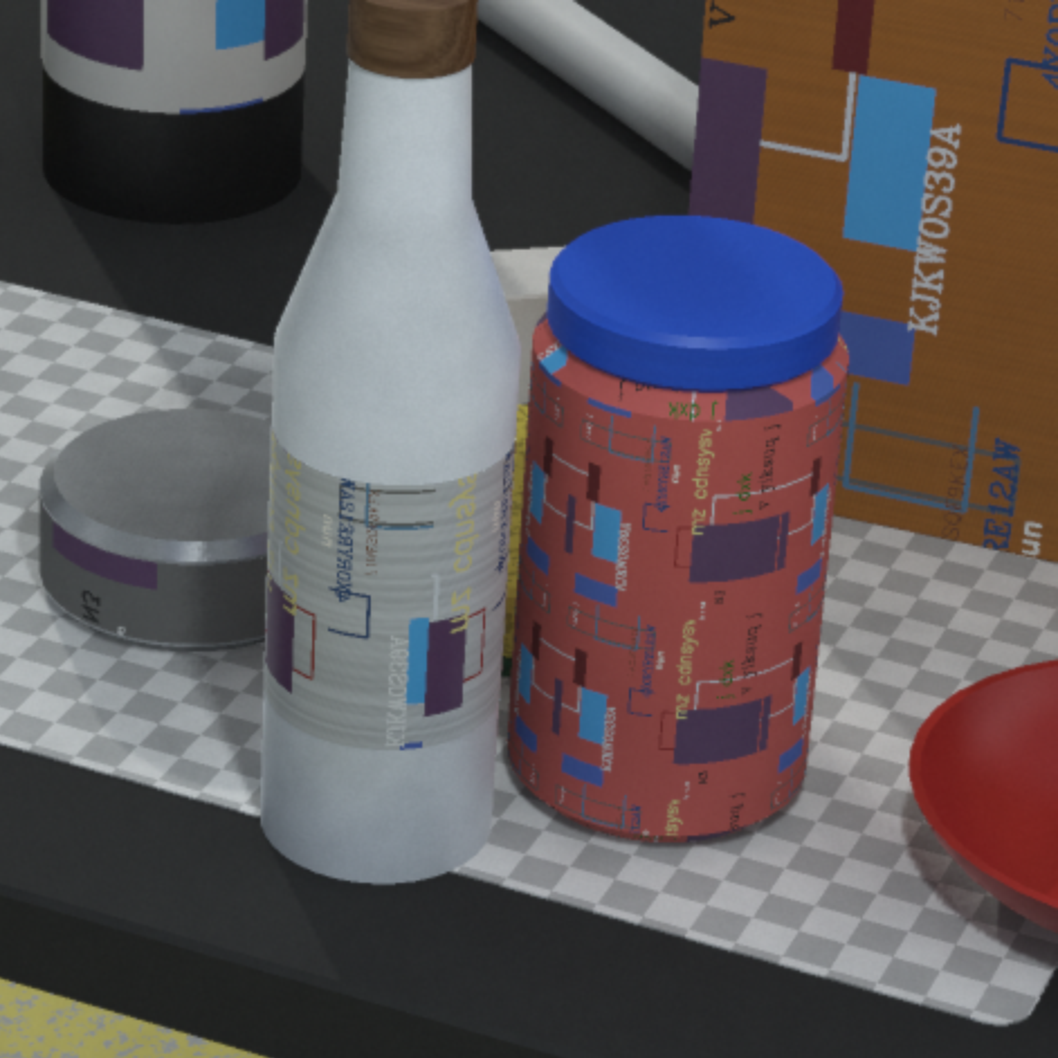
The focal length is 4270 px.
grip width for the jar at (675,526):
7.8 cm
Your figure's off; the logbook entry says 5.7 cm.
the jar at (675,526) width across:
5.7 cm
